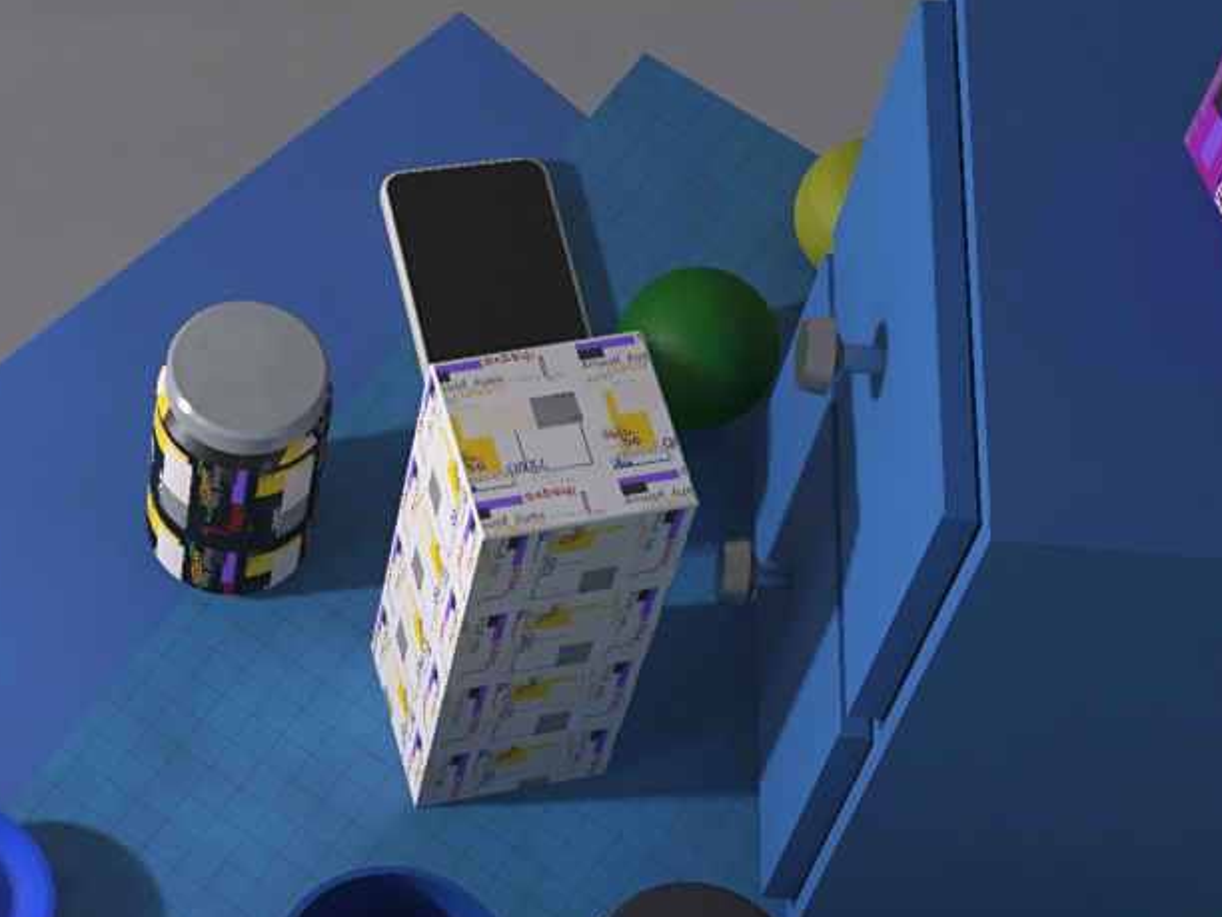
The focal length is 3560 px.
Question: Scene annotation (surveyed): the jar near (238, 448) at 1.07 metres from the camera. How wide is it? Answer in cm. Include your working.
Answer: Distance = 107.0 cm (from the question)
Edge pixels: (155, 437), (321, 458)
Size in the image = sqrt((321 - 155)^2 + (458 - 437)^2) = 167 px
Actual size = distance * size in the image / focal length = 107.0 * 167 / 3560 = 5.0 cm
